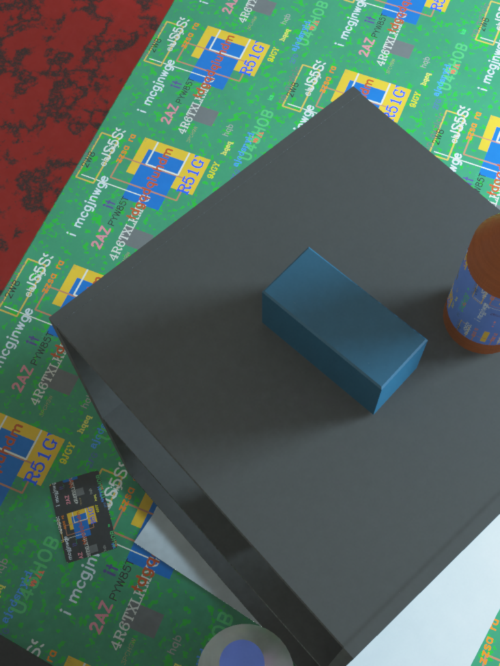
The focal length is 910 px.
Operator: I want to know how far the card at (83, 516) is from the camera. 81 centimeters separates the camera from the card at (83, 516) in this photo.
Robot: 81 centimeters.
